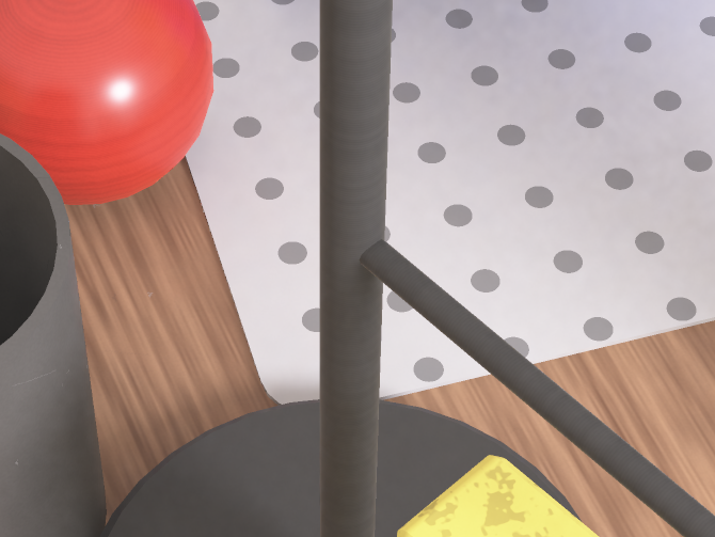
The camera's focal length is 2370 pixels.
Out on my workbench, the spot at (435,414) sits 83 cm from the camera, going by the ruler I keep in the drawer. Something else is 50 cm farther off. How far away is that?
That comes to 133 cm.
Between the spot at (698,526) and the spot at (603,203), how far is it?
35.9 cm
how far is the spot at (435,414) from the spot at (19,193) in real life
Straight line: 17.7 cm.
